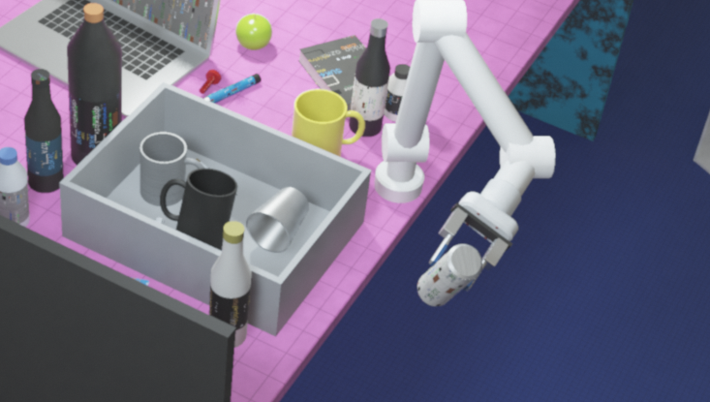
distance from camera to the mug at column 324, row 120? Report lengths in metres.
2.69
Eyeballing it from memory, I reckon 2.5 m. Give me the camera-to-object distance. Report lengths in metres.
2.69
